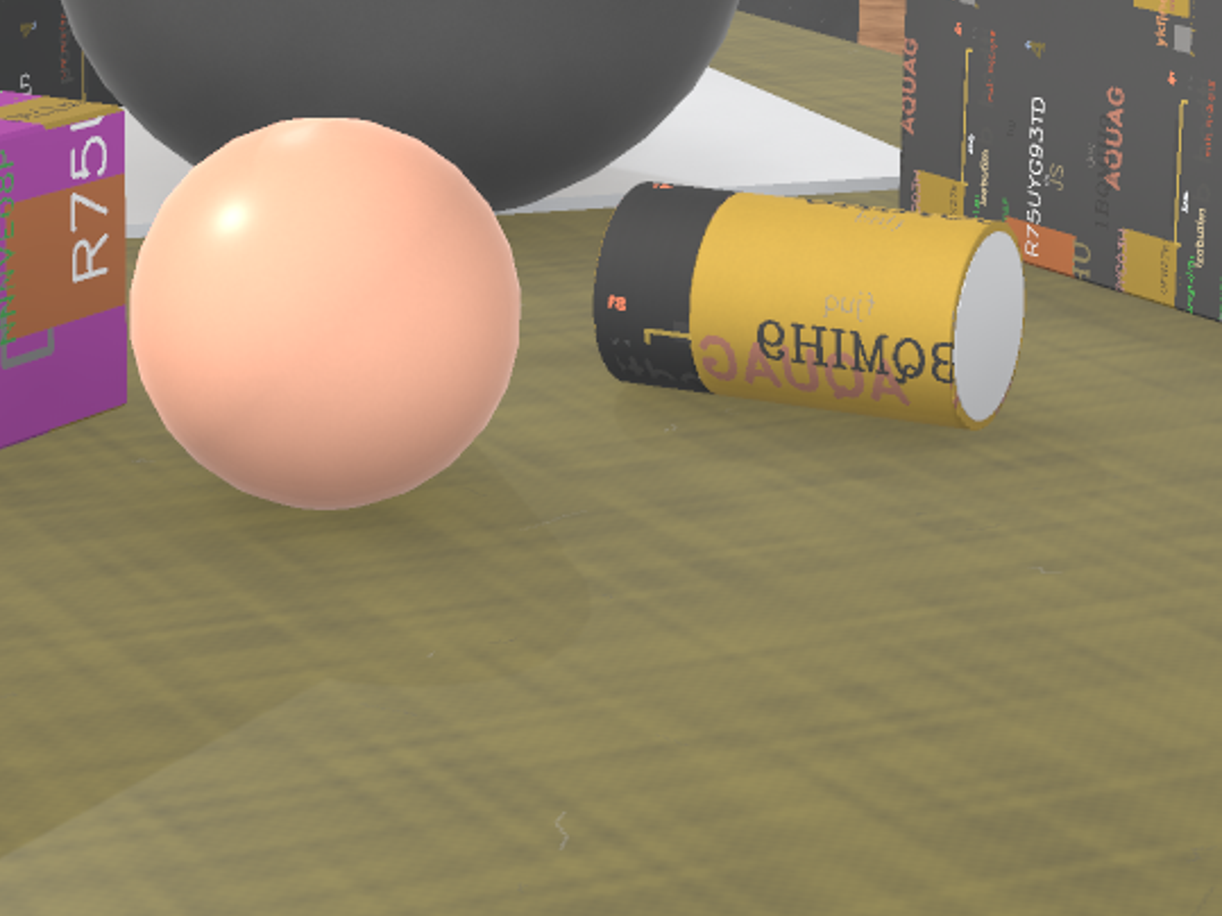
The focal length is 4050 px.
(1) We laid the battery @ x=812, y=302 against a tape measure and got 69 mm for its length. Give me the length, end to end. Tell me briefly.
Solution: 69 mm, as you mentioned.
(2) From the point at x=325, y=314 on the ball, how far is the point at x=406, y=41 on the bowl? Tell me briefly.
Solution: Straight line: 179 mm.
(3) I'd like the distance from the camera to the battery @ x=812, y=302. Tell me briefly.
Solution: Depth: 634 mm.
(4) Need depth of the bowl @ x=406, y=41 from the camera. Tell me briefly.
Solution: 737 mm from the camera.
